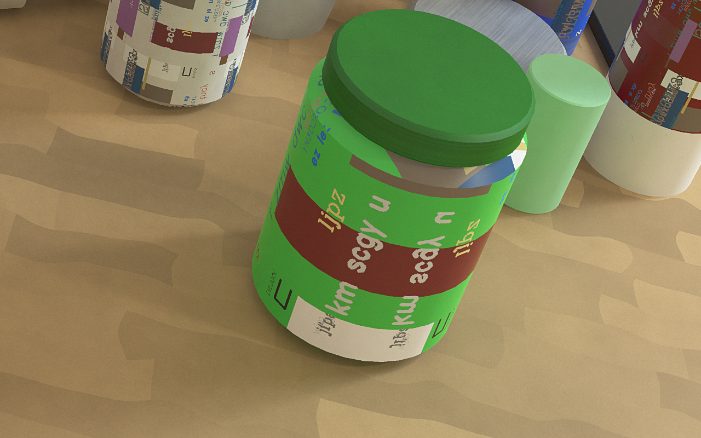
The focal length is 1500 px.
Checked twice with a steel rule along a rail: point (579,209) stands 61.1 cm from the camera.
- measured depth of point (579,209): 61.1 cm.
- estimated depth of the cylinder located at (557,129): 57.2 cm.
